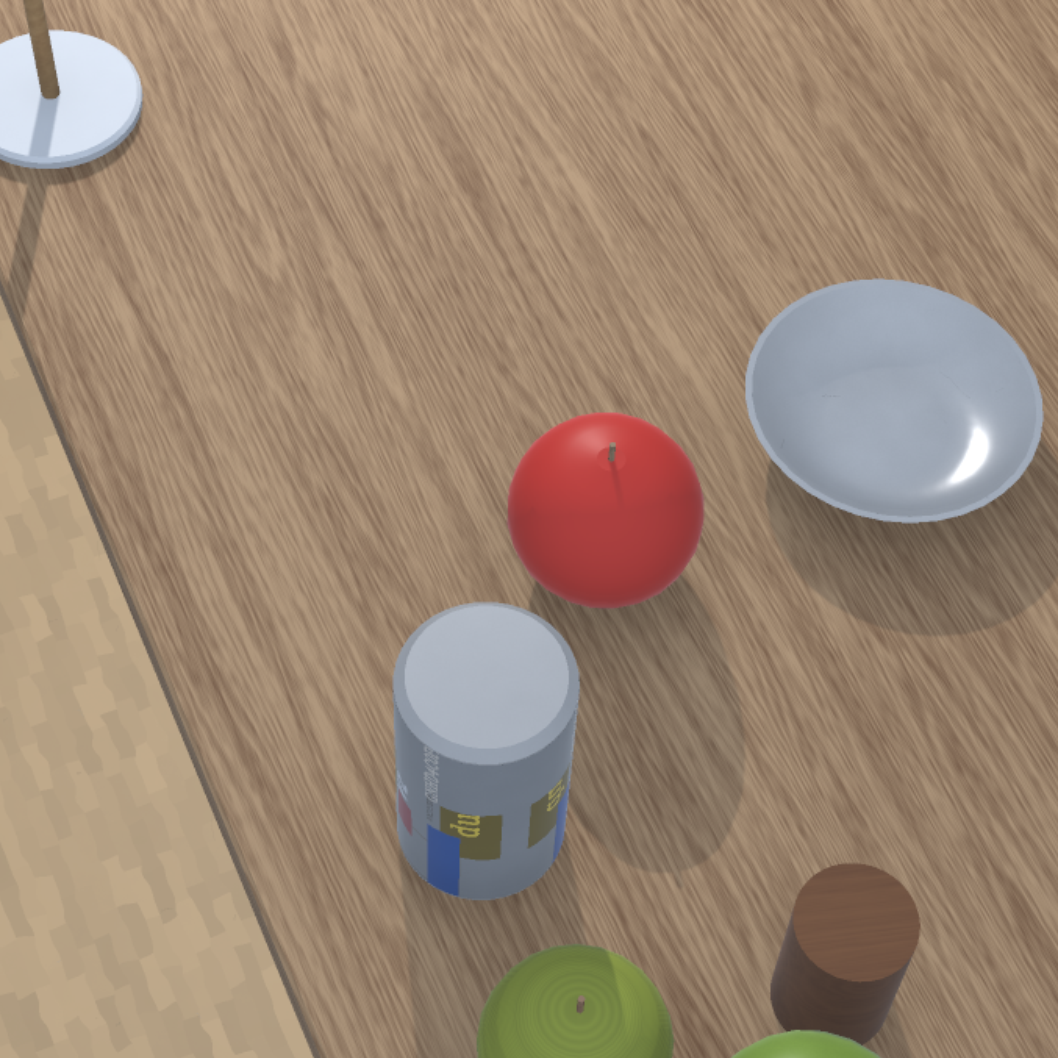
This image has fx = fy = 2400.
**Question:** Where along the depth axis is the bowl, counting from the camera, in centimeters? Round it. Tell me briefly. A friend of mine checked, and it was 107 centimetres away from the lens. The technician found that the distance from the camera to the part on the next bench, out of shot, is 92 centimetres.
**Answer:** 107 centimetres.

